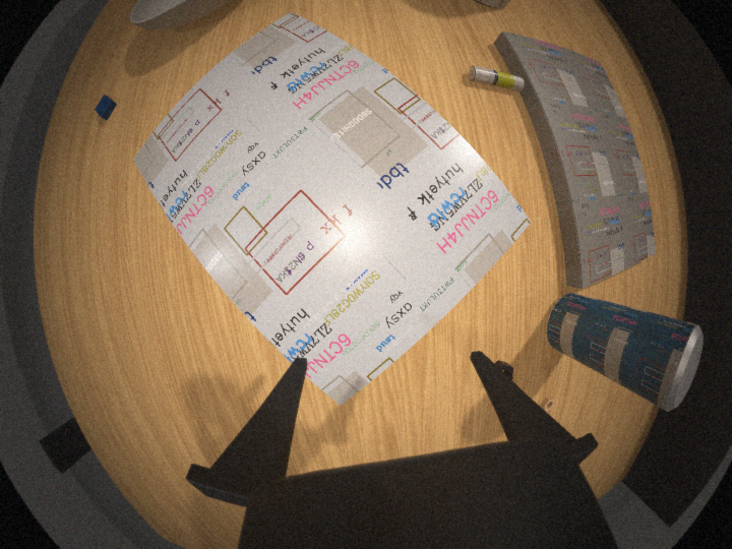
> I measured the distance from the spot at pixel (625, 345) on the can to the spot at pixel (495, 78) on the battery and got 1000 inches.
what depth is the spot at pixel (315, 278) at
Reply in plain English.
That's 6.7 inches.
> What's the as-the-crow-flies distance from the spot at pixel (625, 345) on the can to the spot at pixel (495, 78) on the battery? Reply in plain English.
About 8.6 inches, going by the photo. Is 1000 inches a typo?
